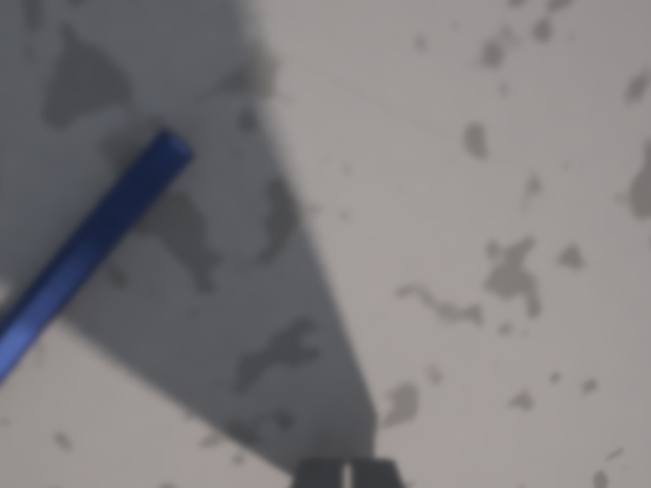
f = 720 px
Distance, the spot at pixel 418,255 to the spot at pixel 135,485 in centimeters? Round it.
5 centimeters
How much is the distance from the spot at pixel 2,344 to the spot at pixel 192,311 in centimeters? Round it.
2 centimeters
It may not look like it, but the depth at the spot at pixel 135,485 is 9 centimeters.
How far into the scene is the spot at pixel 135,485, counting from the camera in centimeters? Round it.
9 centimeters
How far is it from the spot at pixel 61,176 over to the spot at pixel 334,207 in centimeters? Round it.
3 centimeters
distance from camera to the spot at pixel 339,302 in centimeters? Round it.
9 centimeters
